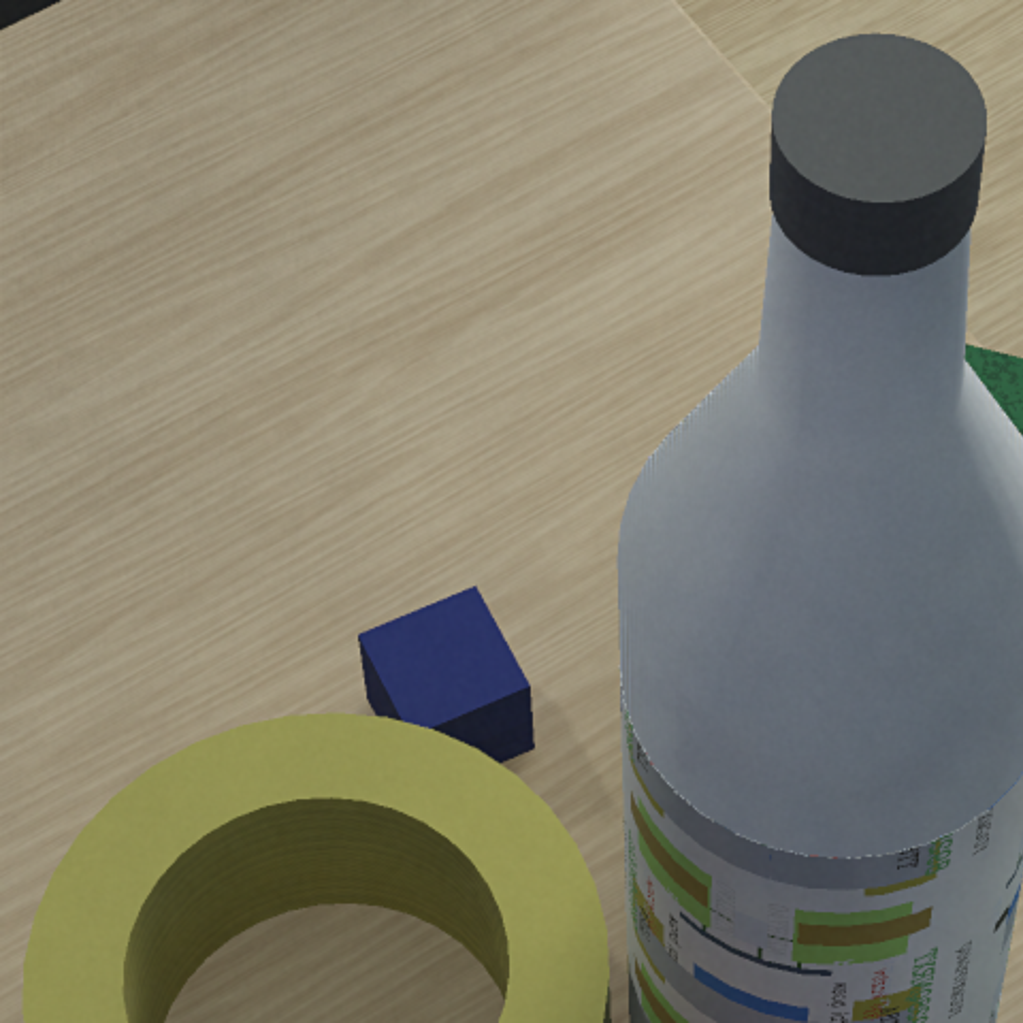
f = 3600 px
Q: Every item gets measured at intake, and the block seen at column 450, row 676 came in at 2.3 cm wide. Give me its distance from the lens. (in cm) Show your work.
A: True span = 2.3 cm, as given
Opposite edges: (384, 717), (516, 662)
Span in the image = √((516 − 384)² + (717 − 662)²) = 143 px
Distance = focal length × true span / span in the image = 3600 × 2.3 / 143 = 57.9 cm
